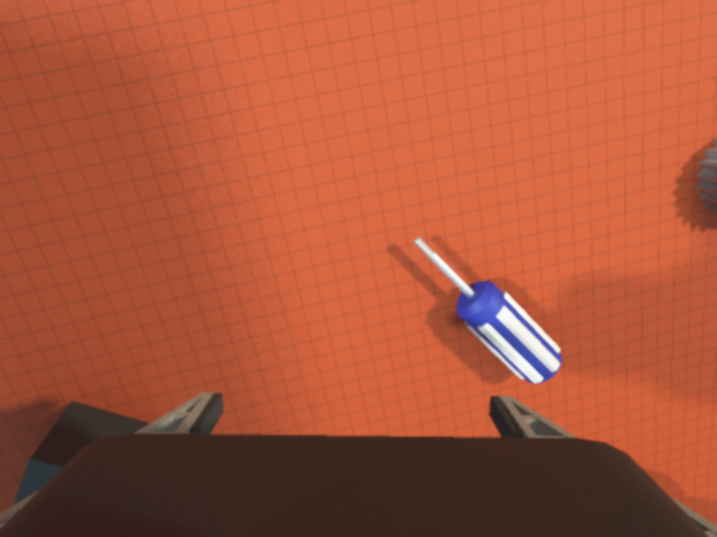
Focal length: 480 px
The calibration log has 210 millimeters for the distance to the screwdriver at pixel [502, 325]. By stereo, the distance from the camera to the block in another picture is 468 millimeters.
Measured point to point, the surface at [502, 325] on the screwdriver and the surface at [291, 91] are 131 millimeters apart.
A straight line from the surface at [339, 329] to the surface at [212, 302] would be 58 millimeters long.
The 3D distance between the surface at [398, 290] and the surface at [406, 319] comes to 16 millimeters.
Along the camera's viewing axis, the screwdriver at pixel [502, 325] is 210 millimeters out.
